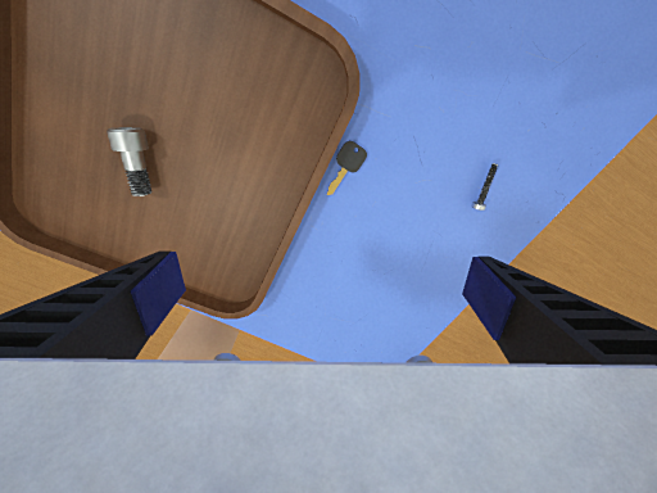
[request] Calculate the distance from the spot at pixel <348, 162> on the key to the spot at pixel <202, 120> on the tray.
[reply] Approx. 0.121 metres
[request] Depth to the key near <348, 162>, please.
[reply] Approx. 0.24 metres
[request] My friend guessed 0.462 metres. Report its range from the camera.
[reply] Approx. 0.24 metres
